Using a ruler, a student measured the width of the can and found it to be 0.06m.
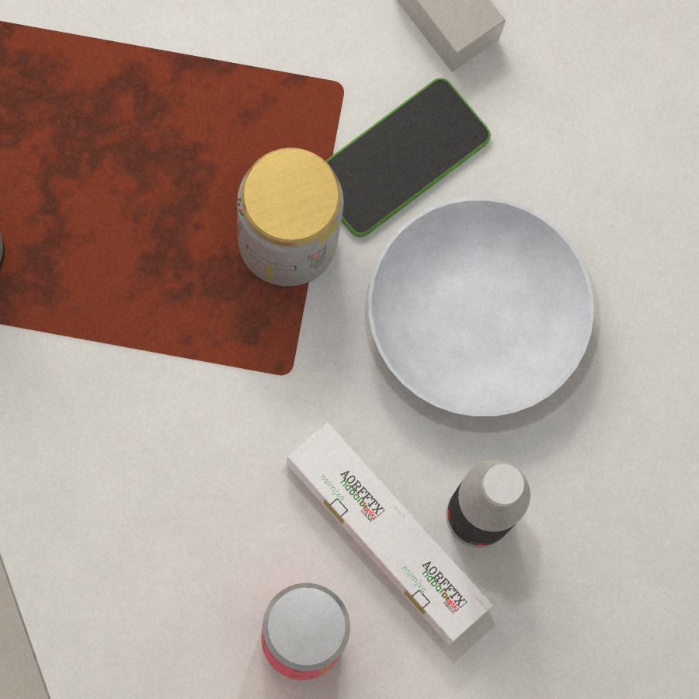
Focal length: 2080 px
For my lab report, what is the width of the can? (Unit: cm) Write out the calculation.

Actual size = 6.0 cm (given)
No estimate is needed, so the answer is 6.0 cm.
